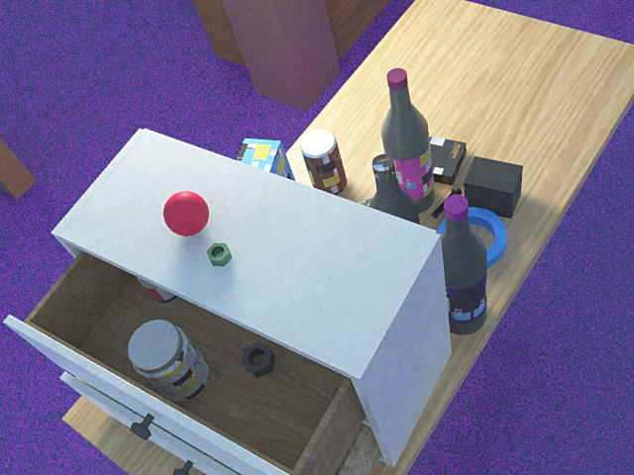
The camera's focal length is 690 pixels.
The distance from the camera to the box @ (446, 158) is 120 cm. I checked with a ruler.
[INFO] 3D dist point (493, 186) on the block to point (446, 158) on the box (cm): 13
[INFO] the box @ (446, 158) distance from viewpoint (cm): 120
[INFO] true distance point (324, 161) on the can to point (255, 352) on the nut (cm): 39
